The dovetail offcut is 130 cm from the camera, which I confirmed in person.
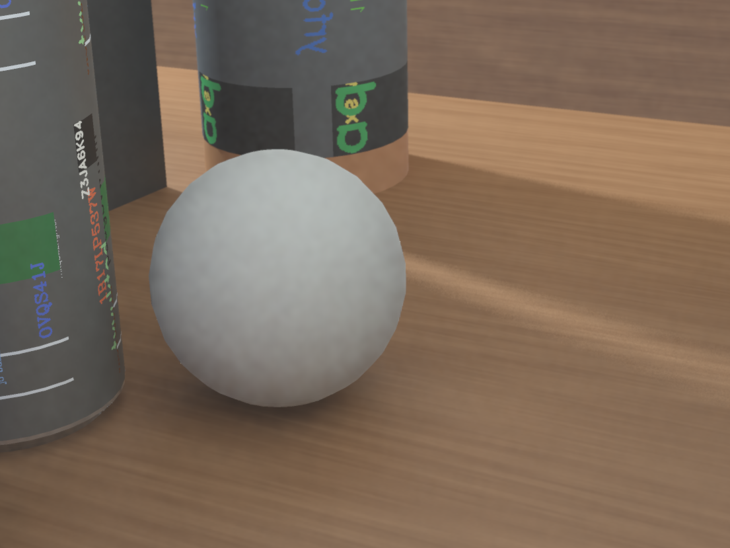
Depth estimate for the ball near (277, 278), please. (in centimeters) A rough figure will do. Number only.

27

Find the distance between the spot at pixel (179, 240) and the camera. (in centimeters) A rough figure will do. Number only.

28

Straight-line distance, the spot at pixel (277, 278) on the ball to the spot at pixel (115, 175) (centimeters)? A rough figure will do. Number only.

17

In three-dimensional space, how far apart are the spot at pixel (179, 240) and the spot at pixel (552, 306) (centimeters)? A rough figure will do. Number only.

11

